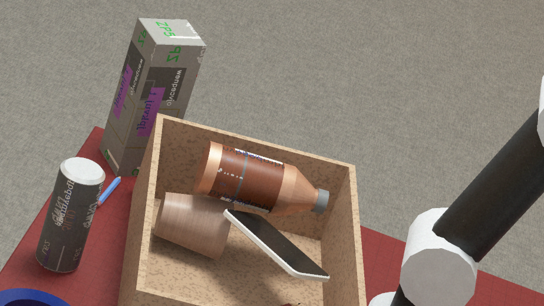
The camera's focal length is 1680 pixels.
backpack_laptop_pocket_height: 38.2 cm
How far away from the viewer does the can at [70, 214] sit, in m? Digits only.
1.91
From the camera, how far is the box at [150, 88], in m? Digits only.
2.11
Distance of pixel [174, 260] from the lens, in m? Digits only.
2.04
